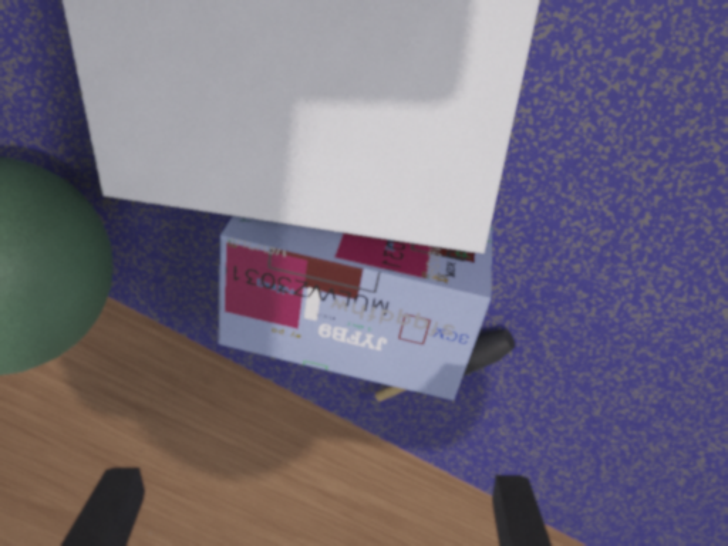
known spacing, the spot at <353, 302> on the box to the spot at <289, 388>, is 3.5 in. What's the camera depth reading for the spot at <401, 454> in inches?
about 10.1 in
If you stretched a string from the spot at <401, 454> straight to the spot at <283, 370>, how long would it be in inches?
about 2.4 in
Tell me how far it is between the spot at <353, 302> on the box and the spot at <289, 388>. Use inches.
3.5 in
